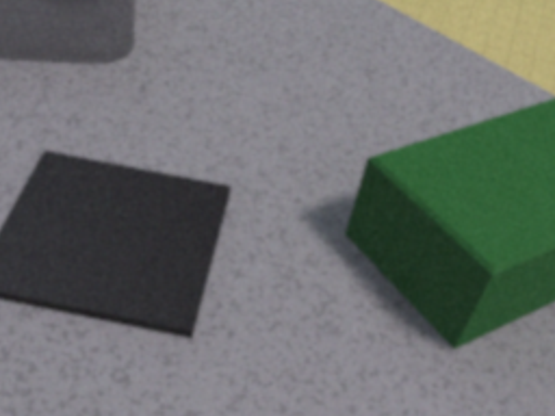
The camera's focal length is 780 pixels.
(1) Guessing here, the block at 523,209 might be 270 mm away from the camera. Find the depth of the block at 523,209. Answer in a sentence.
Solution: It's about 191 mm away.
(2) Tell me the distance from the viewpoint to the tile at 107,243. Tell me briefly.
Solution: Maybe 197 mm.
